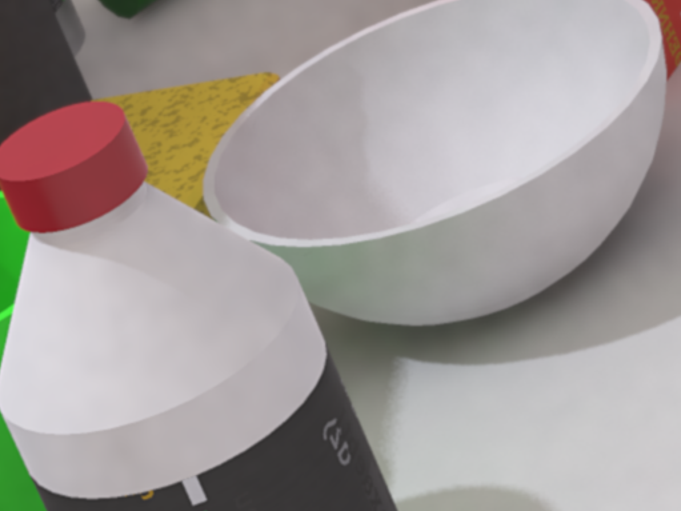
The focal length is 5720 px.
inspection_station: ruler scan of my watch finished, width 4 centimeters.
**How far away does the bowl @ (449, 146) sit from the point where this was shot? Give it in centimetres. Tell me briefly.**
The distance between the lens and the bowl @ (449, 146) is 146.7 centimeters.

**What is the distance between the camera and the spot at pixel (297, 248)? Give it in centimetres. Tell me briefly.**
Along the camera's viewing axis, the spot at pixel (297, 248) is 137.9 centimeters out.

